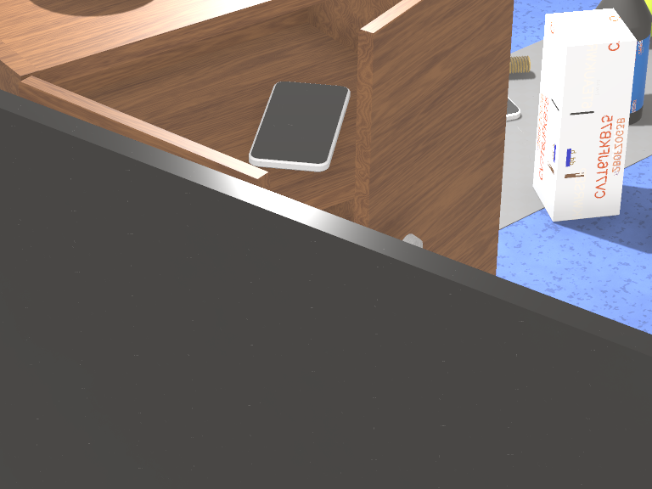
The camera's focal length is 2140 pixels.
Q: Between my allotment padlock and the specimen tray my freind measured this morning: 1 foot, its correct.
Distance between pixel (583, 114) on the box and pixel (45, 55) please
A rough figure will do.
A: about 2 feet
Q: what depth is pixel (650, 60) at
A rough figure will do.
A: about 8 feet
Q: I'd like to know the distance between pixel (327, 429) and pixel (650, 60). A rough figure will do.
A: about 4 feet
